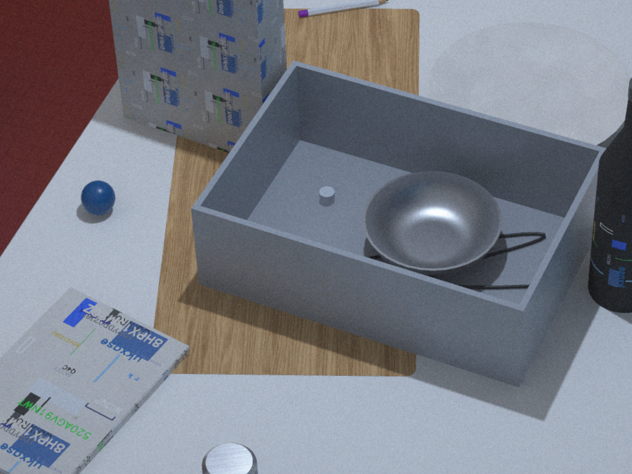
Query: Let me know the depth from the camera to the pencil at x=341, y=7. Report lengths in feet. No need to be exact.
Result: 9 feet.
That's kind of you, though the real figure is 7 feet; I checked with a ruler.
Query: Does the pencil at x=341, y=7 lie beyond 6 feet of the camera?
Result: Yes.
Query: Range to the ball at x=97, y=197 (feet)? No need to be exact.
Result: 6 feet.
